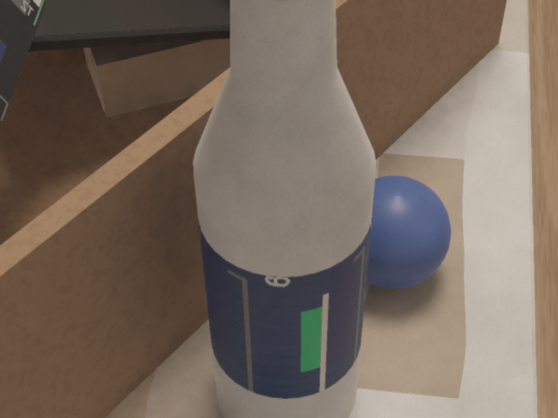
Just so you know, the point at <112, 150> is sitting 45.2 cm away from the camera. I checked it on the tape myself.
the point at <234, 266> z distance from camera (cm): 28.7
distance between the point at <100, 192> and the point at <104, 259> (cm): 2.6
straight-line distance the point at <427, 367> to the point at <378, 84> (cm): 11.6
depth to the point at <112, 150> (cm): 45.2
